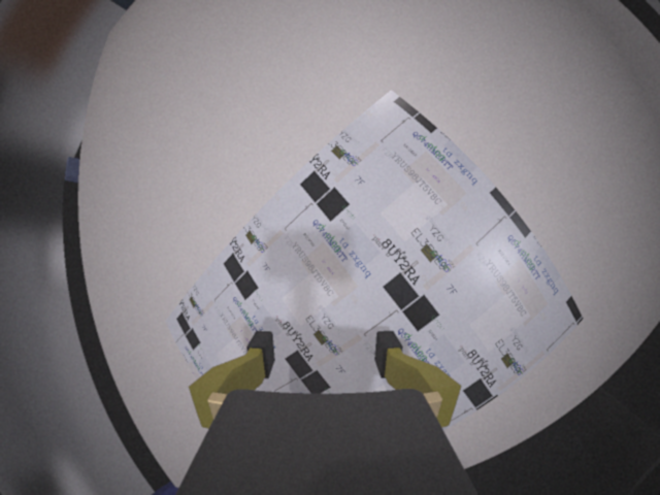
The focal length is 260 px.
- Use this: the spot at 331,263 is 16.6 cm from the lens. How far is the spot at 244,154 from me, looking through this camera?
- 19.5 cm
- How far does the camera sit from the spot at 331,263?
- 16.6 cm
